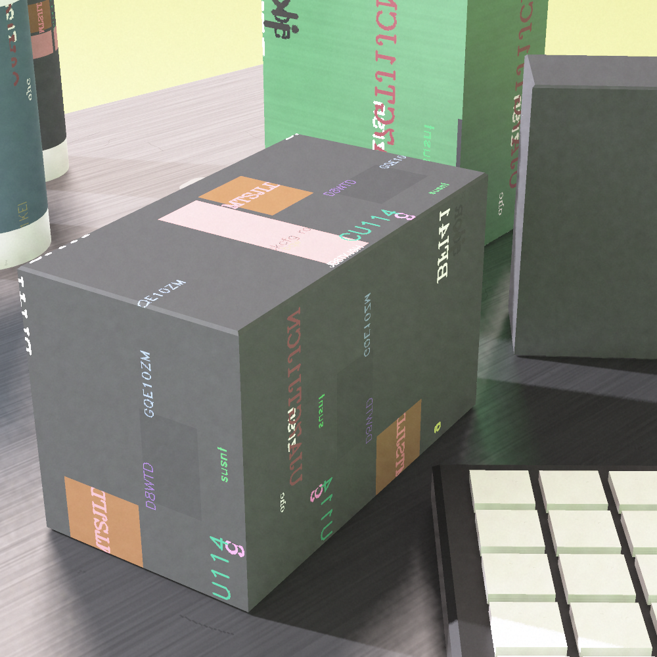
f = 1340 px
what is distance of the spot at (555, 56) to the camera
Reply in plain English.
The spot at (555, 56) sits 448 mm from the camera.
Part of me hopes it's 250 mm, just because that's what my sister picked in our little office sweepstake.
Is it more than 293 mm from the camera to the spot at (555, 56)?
Yes
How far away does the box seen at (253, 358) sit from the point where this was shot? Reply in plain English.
The camera sees the box seen at (253, 358) at a depth of 310 mm.
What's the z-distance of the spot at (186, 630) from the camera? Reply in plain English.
Relative to the camera, the spot at (186, 630) sits at a depth of 332 mm.
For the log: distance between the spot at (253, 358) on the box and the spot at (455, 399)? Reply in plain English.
In the real scene, the spot at (253, 358) on the box and the spot at (455, 399) are separated by 121 mm, point to point.
